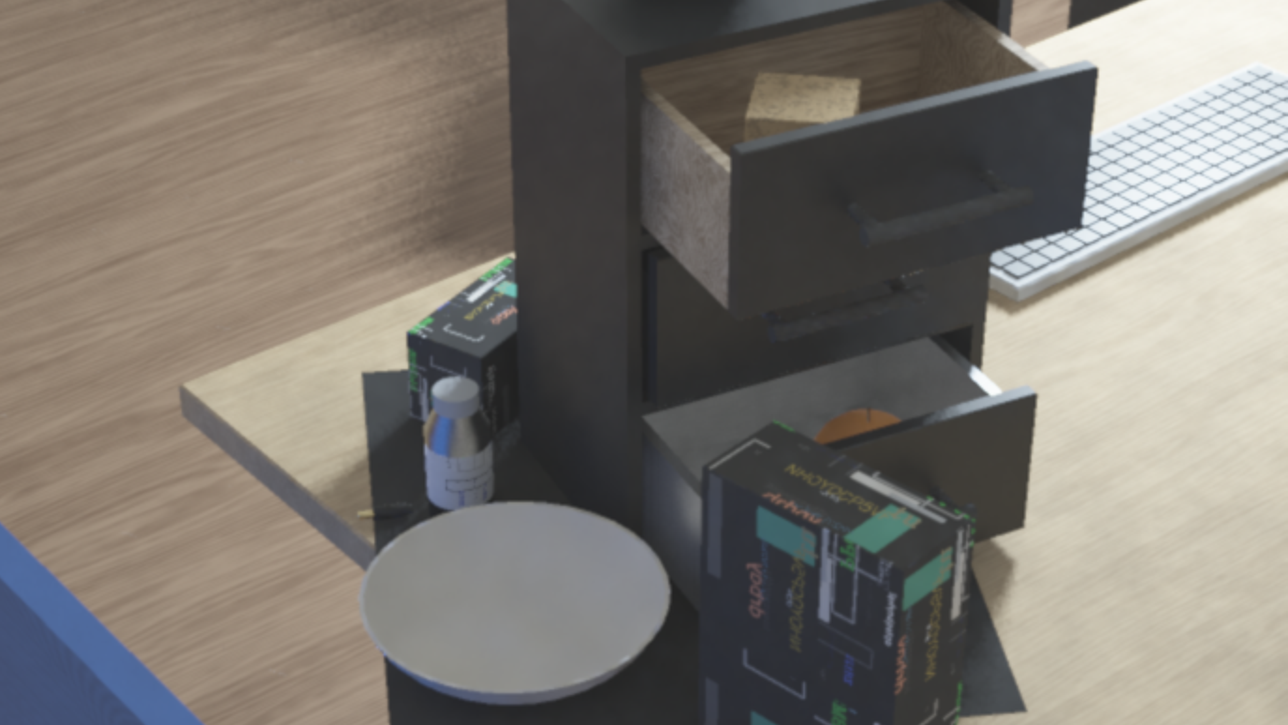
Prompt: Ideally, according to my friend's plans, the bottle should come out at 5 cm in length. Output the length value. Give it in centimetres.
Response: It comes to about 9 cm.

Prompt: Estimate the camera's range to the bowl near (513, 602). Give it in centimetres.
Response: Close to 170 cm.

